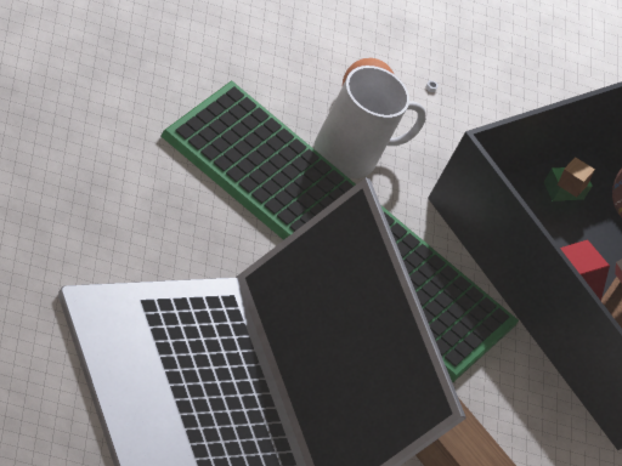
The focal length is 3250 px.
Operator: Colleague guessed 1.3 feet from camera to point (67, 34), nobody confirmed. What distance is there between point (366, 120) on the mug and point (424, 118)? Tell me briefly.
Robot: 0.3 feet
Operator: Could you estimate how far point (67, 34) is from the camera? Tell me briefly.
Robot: Looks like 12.2 feet.
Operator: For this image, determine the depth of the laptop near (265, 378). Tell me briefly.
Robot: It's about 11.4 feet away.
